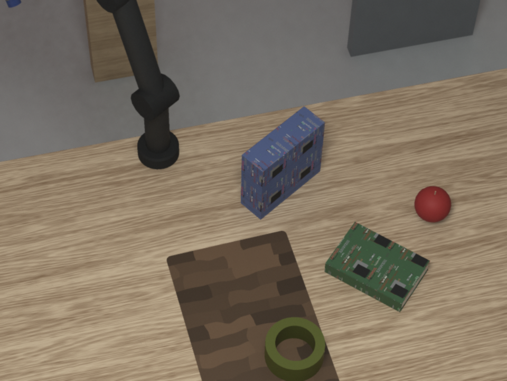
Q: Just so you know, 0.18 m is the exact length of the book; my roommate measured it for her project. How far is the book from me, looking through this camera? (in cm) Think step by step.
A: Physical size ≈ 18.0 cm, as given
Edge pixels: (338, 245), (416, 287)
Size in the image = √((416 − 338)² + (287 − 245)²) = 89 px
Focal length ≈ 1370 px
Distance from the camera = focal length × physical size ÷ size in the image = 1370 × 18.0 ÷ 89 = 277.1 cm
